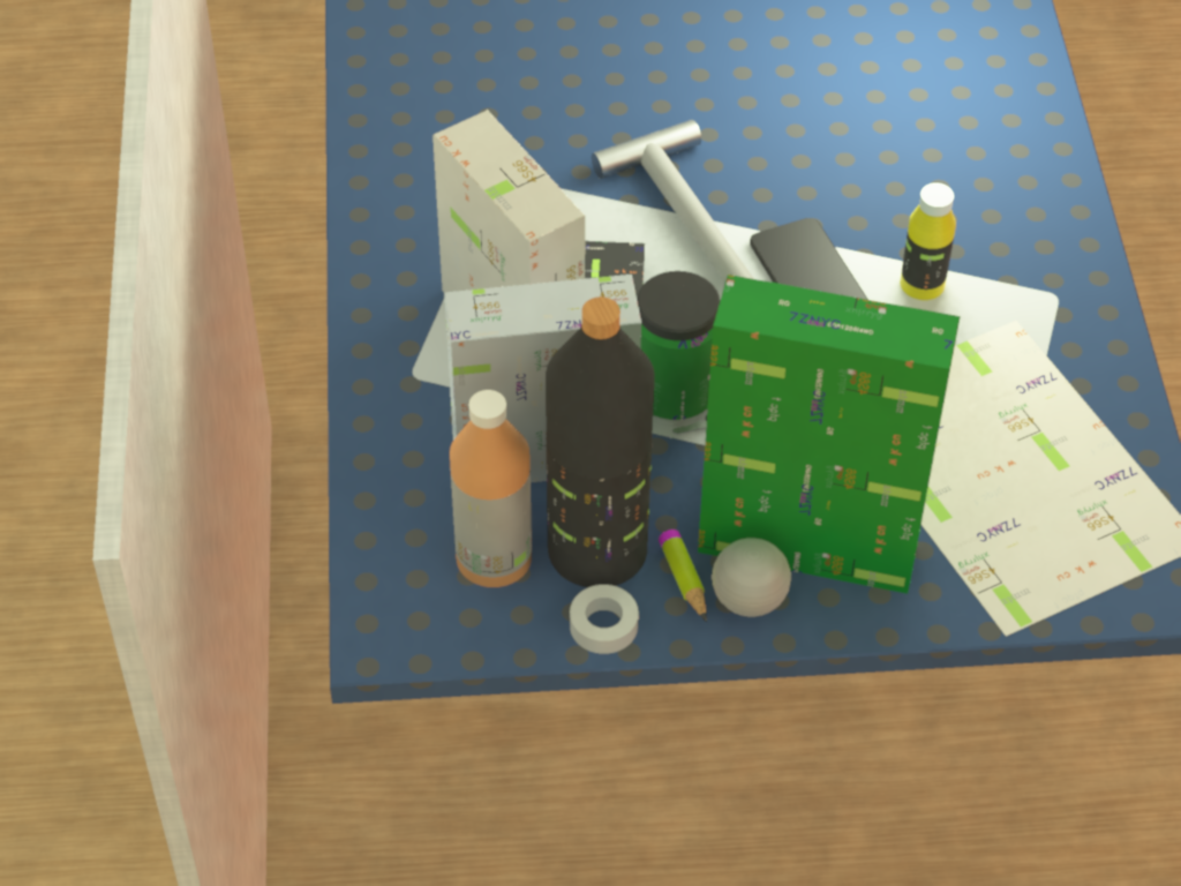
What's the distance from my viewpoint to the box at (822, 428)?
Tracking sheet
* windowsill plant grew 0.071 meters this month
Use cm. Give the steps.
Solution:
Actual size: about 18.5 cm
Opposite edges: (707, 412), (933, 454)
Apparent size = sqrt((933 - 707)^2 + (454 - 412)^2) = 230 px
Focal length: about 2420 px
Depth = focal length * actual size / apparent size = 2420 * 18.5 / 230 = 194.7 cm
